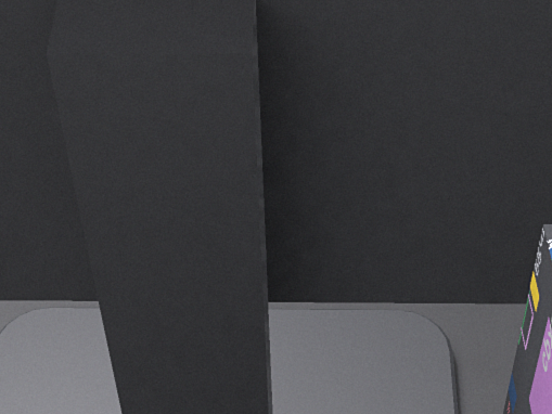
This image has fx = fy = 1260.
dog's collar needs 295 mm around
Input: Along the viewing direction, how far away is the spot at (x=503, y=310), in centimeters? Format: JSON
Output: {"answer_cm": 62.1}
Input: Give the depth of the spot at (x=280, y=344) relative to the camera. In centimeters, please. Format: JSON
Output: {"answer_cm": 59.9}
